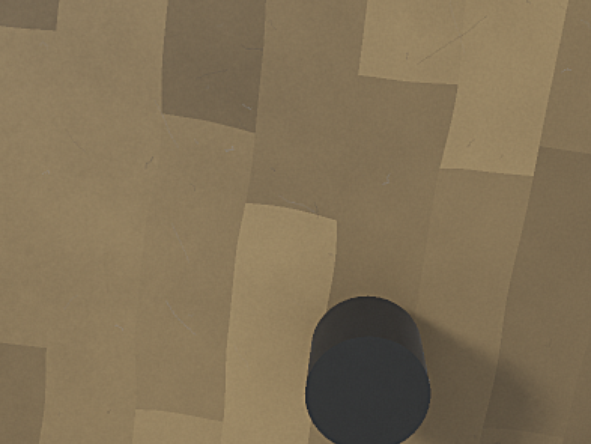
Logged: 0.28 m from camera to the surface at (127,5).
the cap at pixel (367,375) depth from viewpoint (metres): 0.263
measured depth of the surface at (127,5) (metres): 0.28
